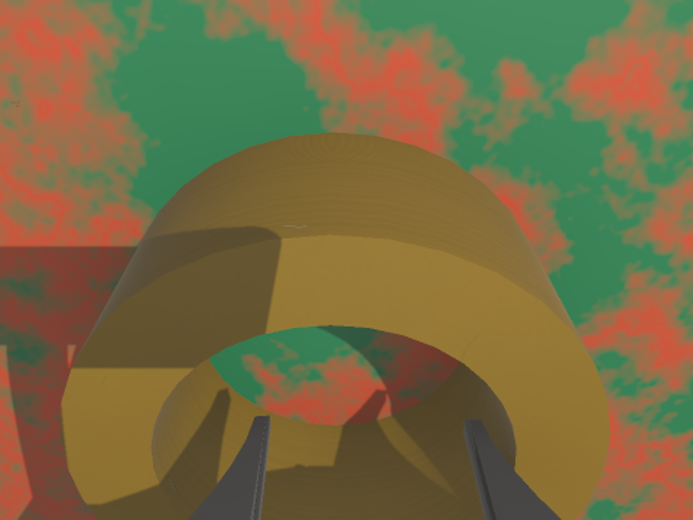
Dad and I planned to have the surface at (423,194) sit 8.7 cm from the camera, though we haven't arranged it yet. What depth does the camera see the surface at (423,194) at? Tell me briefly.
Roughly 11.9 cm from the viewpoint.

